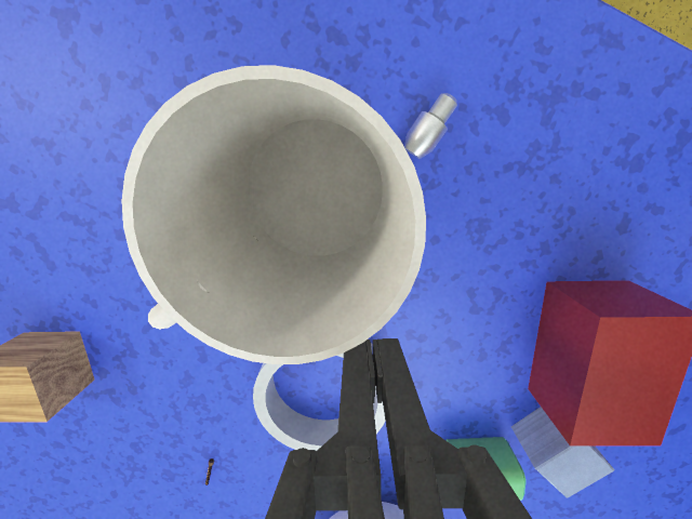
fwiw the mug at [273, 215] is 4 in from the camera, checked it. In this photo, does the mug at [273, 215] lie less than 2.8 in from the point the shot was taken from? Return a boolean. False
